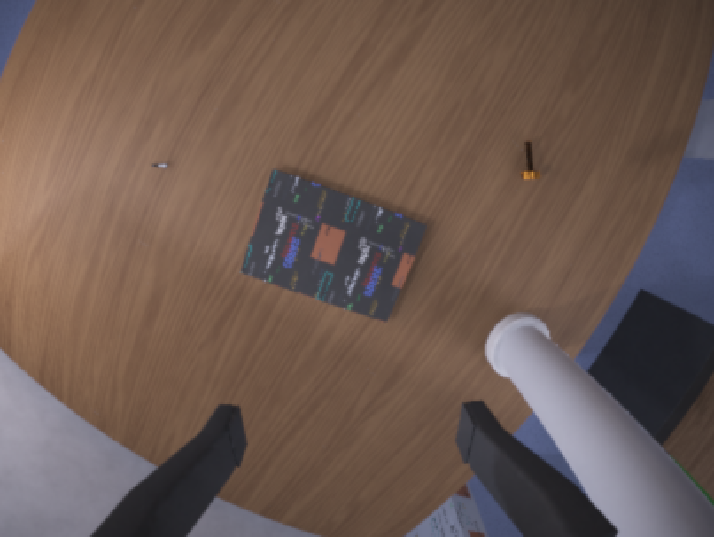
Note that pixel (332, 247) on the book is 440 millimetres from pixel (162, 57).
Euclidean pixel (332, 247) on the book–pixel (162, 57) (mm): 440
